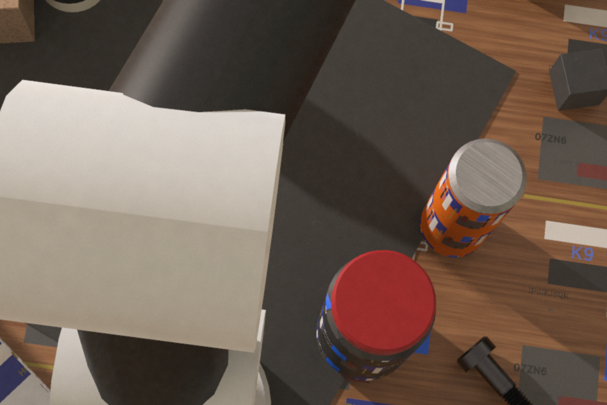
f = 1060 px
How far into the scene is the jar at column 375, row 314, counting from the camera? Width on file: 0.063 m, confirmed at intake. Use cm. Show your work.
Actual span = 6.3 cm (given)
Endpoints: (335, 275), (412, 352)
Apparent span = √((412 - 335)² + (352 - 275)²) = 109 px
Depth = focal length · actual span / apparent span = 1060 · 6.3 / 109 = 61.3 cm
